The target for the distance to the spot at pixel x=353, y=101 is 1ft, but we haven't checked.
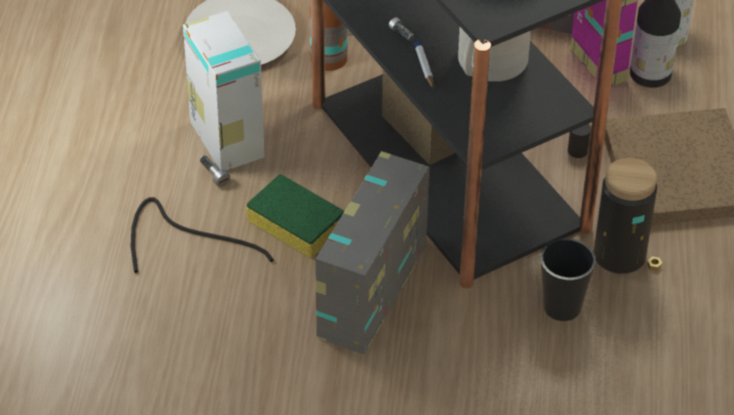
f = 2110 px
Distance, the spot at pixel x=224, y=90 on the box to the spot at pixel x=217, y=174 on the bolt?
around 0.4ft
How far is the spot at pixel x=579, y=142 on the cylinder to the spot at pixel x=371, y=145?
around 0.9ft
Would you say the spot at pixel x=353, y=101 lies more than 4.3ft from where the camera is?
yes
